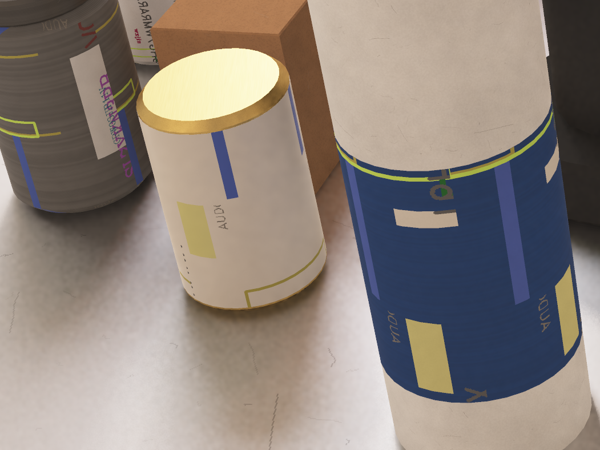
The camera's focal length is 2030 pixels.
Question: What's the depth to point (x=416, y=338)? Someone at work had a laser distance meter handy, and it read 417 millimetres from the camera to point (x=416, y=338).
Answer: 417 millimetres

